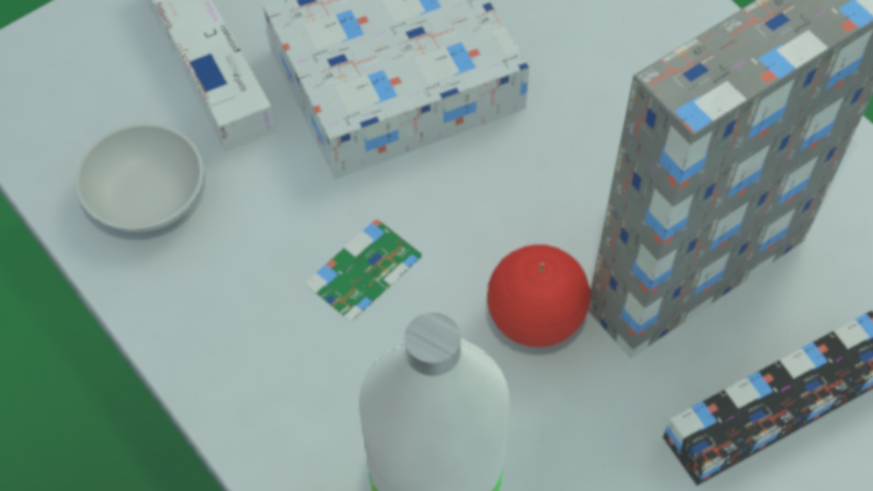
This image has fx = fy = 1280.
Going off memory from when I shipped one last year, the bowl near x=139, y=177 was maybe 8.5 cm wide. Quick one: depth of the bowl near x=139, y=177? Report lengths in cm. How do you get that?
True span ~ 10.4 cm
Endpoints: (76, 178), (201, 178)
Span in pixels = 201 - 76 = 125 px
Distance = focal length * true span / span in pixels = 1280 * 10.4 / 125 = 106.5 cm
